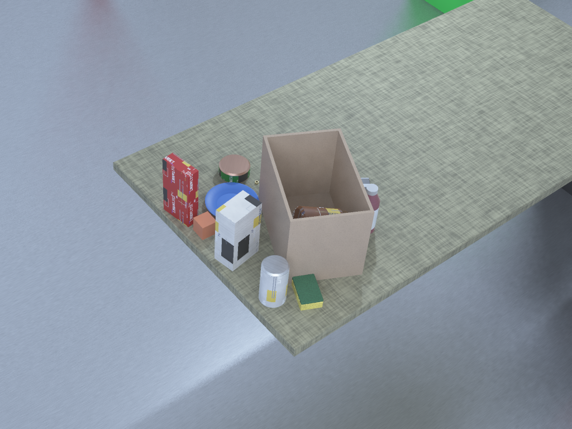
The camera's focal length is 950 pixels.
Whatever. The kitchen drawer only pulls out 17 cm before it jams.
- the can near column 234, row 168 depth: 252 cm
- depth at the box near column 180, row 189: 234 cm
